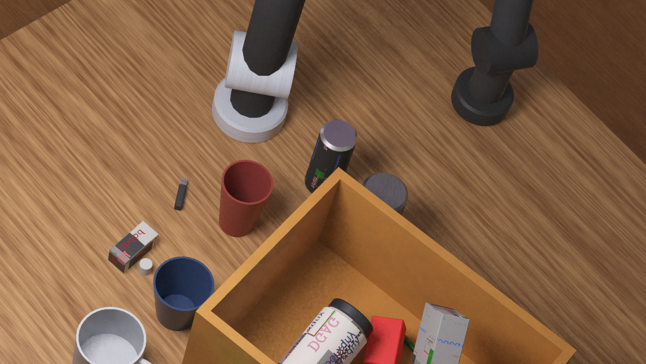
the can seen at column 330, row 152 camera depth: 2.48 m
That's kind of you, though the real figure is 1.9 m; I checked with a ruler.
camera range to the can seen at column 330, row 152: 1.9 m
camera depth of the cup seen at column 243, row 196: 1.93 m
